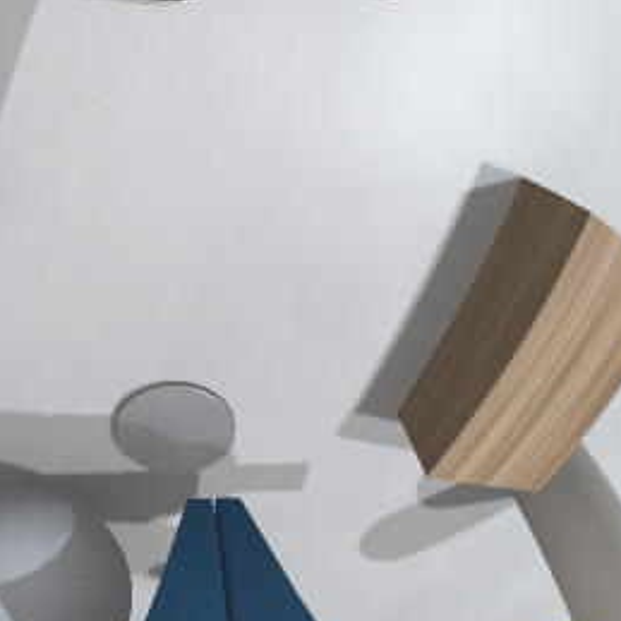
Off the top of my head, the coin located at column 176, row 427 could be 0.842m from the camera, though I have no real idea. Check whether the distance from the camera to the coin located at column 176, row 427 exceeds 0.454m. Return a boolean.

false

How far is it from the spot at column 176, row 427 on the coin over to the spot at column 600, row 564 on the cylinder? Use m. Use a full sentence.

The Euclidean distance from the spot at column 176, row 427 on the coin to the spot at column 600, row 564 on the cylinder measures 0.107m.

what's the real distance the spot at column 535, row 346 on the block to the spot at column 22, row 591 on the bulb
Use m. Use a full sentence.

The Euclidean distance from the spot at column 535, row 346 on the block to the spot at column 22, row 591 on the bulb measures 0.099m.

